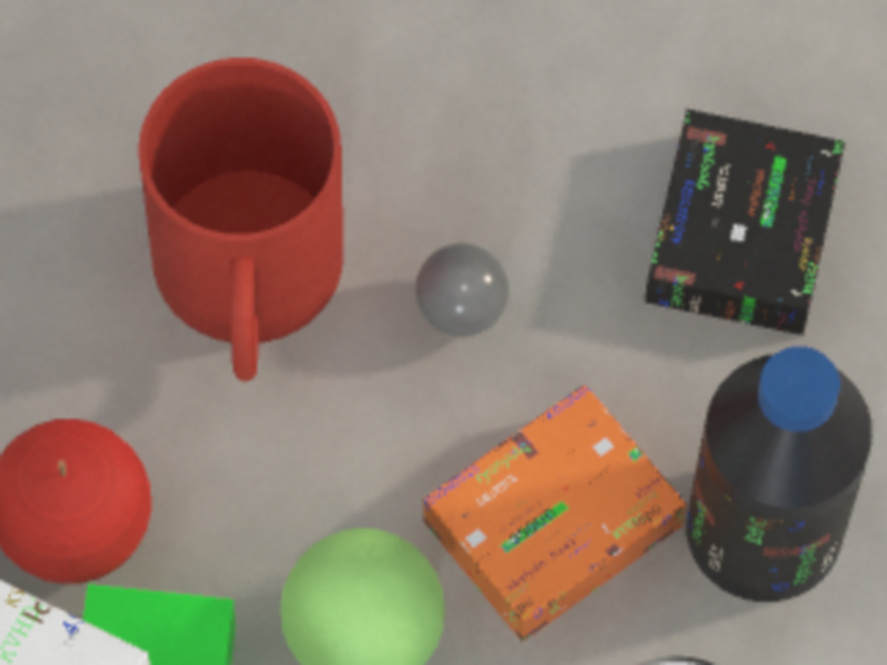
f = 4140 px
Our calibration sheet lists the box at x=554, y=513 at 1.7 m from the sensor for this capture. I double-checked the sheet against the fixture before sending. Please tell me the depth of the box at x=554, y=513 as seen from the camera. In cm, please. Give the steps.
Distance from the camera ≈ 170.0 cm (from the question)
Answer: 170.0 cm
